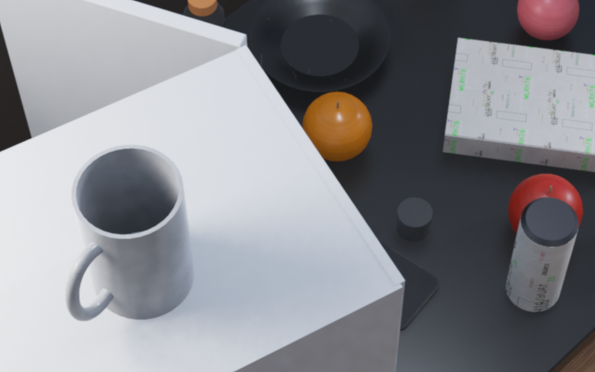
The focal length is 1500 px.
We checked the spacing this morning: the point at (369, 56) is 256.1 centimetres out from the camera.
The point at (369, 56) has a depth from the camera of 256.1 centimetres.
